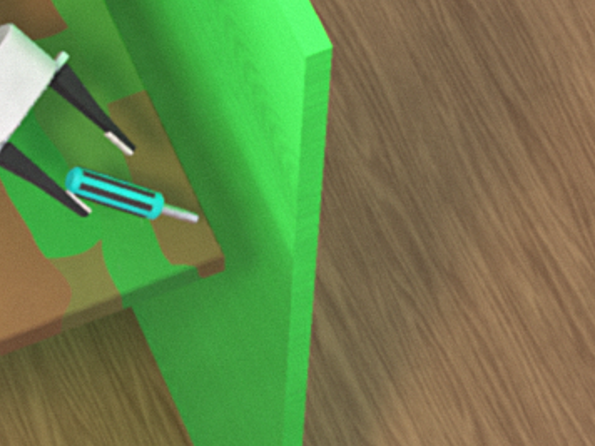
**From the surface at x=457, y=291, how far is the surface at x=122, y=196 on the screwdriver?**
1.16 meters

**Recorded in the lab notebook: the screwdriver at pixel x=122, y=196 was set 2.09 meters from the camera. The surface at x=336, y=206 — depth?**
3.24 meters

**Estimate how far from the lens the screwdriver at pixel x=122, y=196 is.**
2.09 meters

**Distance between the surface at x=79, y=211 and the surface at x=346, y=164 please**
1.21 meters

